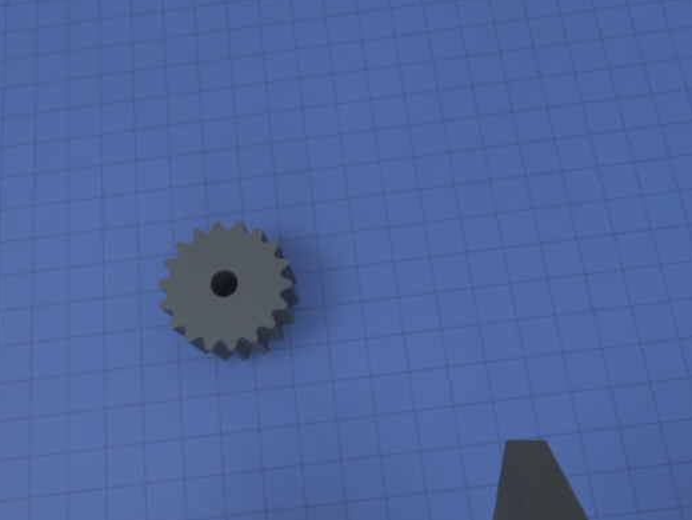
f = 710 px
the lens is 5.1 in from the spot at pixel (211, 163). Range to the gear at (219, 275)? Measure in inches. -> Depth: 4.5 in.
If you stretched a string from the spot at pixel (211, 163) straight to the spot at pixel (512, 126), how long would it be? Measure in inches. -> 2.2 in
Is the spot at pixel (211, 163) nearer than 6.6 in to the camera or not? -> yes
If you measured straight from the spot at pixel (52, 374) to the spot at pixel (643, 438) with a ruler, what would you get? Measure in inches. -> It comes to 3.8 in.
